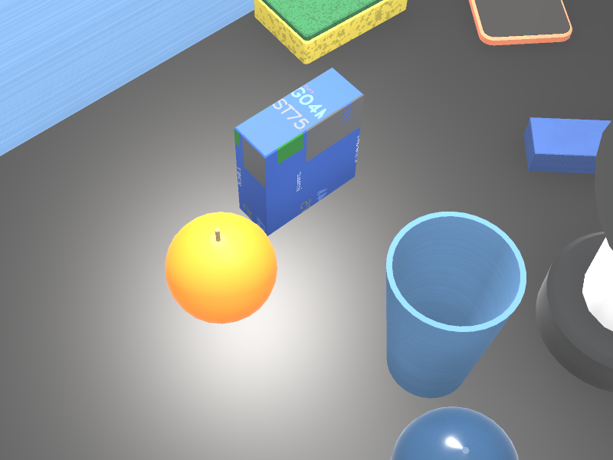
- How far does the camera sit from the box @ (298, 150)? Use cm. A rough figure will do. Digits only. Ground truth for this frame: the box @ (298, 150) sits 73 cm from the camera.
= 73
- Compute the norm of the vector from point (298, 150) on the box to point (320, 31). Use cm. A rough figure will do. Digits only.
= 21
